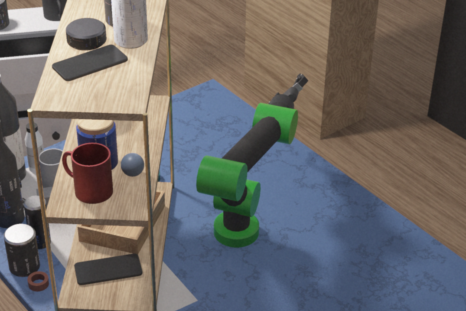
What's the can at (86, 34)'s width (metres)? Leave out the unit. 0.08
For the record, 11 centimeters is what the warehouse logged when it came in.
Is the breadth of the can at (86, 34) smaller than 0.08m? Nope
